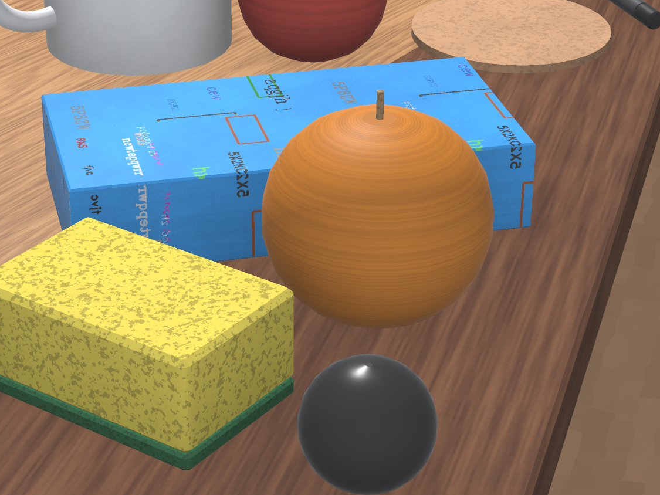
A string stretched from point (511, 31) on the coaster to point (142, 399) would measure 38 cm.
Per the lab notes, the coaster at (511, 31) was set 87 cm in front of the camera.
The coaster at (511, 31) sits 87 cm from the camera.
